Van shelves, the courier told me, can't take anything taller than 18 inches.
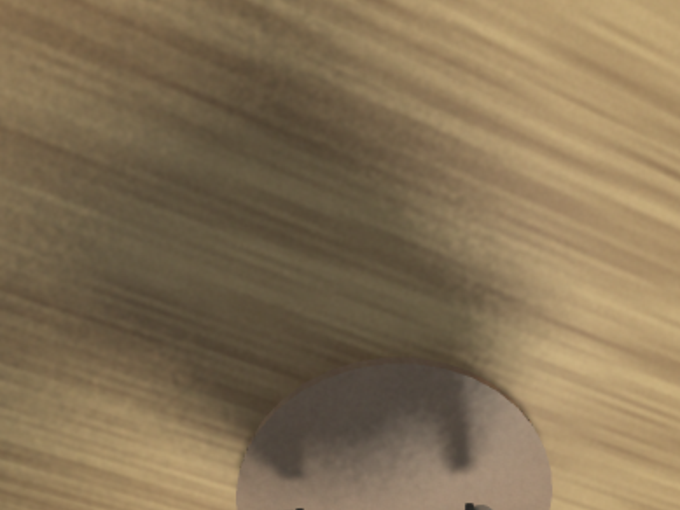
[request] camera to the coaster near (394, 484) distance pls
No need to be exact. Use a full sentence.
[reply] Measured from the camera, the coaster near (394, 484) is 6 inches away.
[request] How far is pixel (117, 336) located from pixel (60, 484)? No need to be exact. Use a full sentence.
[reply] Pixel (117, 336) and pixel (60, 484) are 2 inches apart.
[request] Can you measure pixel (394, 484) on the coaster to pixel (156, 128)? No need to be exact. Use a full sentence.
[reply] The straight-line distance between pixel (394, 484) on the coaster and pixel (156, 128) is 4 inches.
